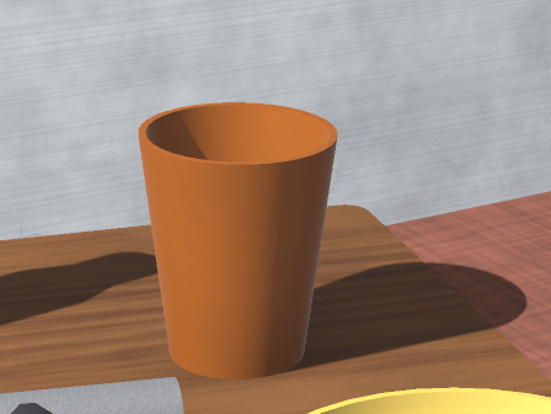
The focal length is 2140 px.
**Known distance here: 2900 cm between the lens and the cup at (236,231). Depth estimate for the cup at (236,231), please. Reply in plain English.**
I think there's been a mix-up: it looks like 81.9 cm, not 2900 cm.

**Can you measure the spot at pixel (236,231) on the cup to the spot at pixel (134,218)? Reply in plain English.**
Around 54.7 cm.

